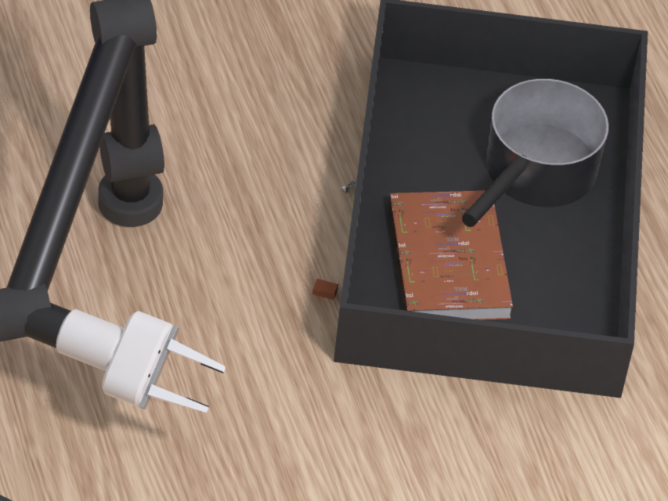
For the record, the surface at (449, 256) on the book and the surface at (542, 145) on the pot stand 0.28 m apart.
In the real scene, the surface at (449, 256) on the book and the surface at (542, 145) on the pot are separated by 0.28 m, point to point.
